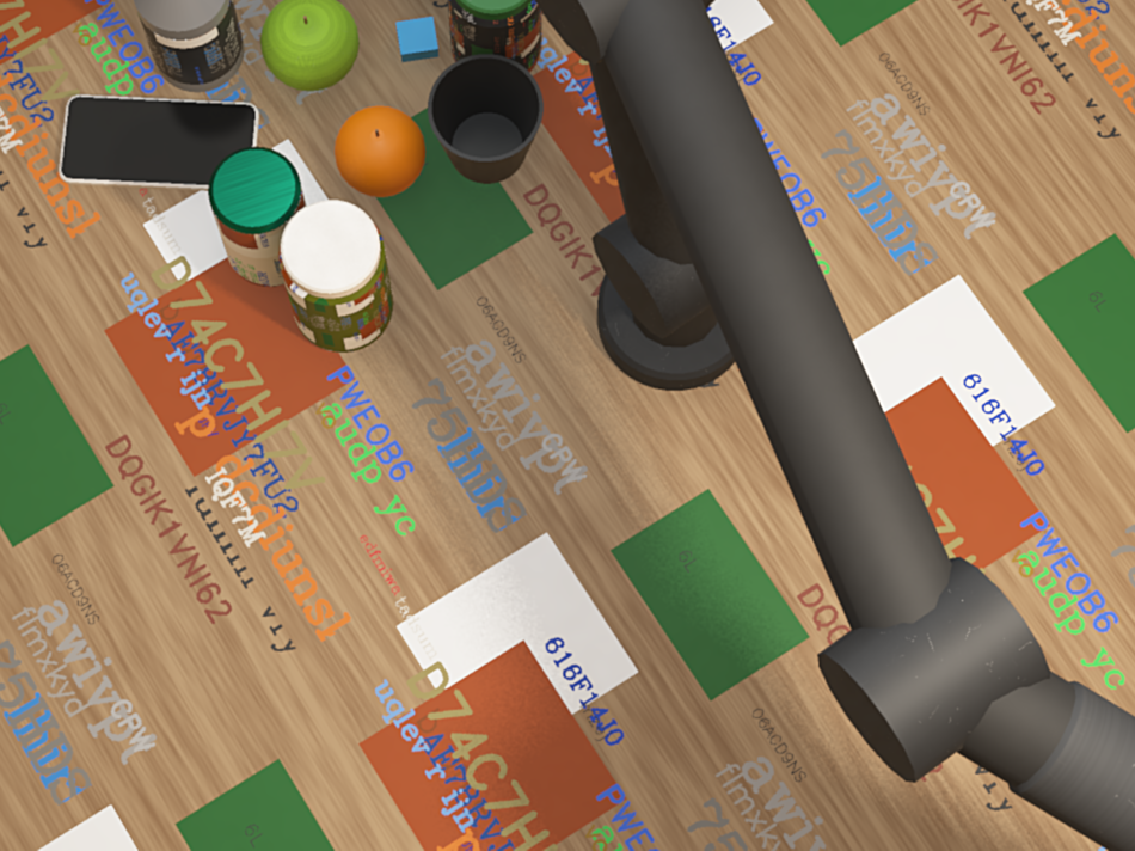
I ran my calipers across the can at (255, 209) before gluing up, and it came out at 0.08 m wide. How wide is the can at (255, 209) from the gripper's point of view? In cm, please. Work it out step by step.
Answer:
True size ≈ 8.0 cm (given)
So the width is 8.0 cm.
